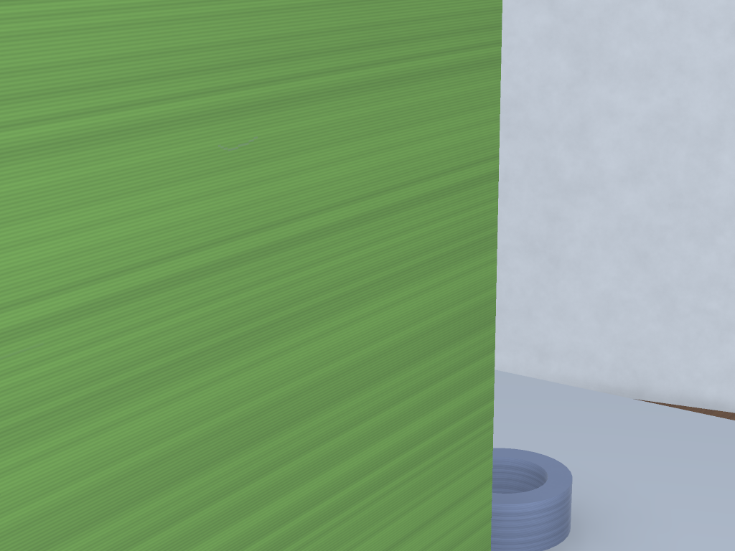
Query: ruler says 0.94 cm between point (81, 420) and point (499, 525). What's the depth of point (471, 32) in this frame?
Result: roughly 22.5 cm
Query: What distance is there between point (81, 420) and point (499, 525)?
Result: I think there's been a mix-up: it looks like 31.3 cm, not 0.94 cm.
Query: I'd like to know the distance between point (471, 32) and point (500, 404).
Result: roughly 38.9 cm
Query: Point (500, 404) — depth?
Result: roughly 60 cm
